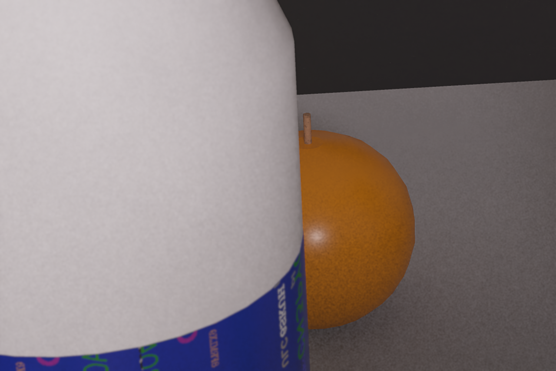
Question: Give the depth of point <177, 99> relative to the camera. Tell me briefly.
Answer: Looks like 0.237 metres.

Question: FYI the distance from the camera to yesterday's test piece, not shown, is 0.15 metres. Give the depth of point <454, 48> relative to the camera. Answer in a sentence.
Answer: I'd estimate 2.665 metres.

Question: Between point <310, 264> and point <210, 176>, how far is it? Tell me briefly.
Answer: Around 0.262 metres, point to point.

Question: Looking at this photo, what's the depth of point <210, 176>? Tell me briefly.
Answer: About 0.244 metres.

